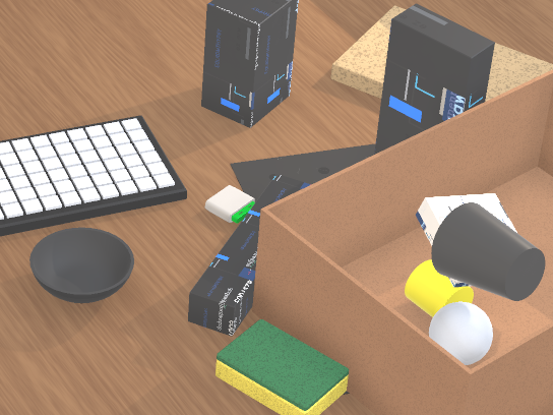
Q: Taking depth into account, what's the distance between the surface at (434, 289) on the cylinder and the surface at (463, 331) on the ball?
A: 0.07 m.
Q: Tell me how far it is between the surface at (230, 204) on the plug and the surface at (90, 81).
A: 0.26 m.
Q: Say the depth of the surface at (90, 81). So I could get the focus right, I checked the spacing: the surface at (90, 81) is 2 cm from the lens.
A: I think there's been a mix-up: it looks like 2.04 m, not 2 cm.
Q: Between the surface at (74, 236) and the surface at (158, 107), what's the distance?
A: 0.25 m.
